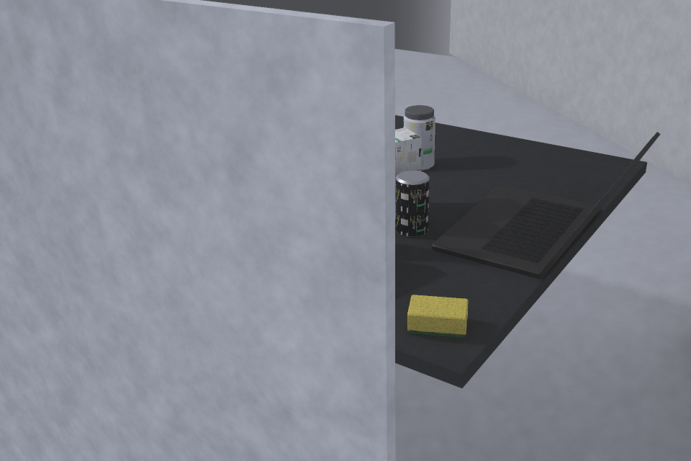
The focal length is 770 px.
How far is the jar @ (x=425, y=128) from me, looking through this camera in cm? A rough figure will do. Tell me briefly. The jar @ (x=425, y=128) sits about 179 cm away.
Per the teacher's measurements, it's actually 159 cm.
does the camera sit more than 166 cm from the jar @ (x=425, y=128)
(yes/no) No
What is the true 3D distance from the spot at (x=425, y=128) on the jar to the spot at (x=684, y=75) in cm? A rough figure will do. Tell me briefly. It comes to 232 cm.
